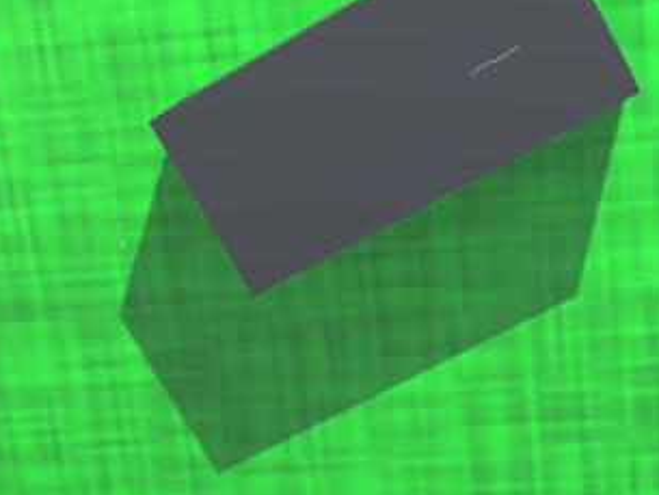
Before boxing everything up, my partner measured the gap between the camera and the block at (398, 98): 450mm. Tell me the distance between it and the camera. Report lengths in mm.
450mm
